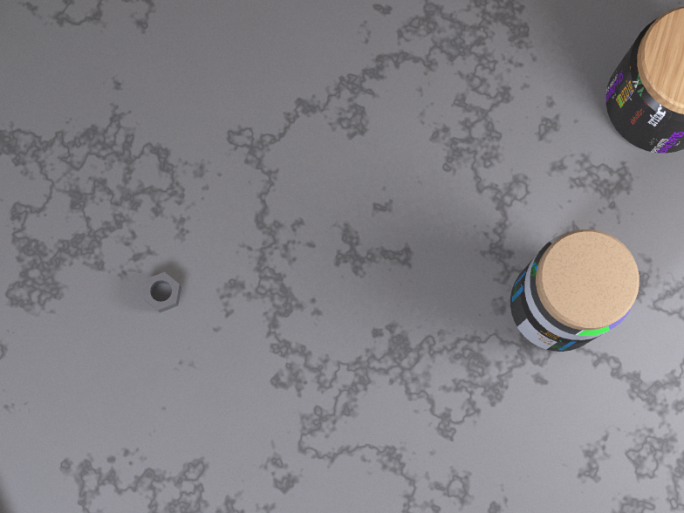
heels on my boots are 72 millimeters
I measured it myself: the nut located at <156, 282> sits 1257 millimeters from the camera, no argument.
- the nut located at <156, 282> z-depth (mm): 1257
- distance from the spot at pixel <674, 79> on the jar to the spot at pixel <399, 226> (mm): 320
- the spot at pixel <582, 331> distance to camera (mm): 1128
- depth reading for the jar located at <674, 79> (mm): 1172
